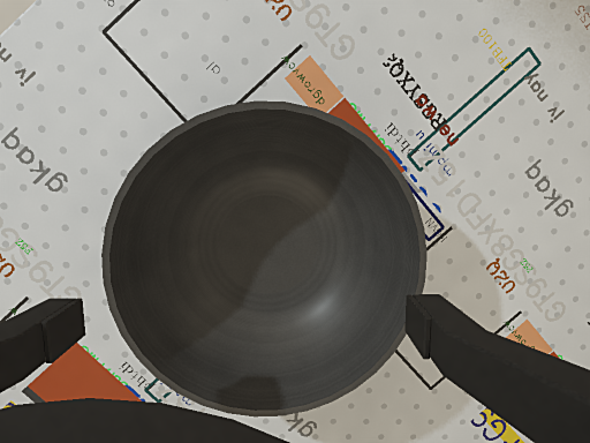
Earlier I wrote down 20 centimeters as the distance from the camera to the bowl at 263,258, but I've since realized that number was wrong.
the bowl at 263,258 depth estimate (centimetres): 21
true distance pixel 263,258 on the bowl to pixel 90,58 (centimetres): 13
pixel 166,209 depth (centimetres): 19
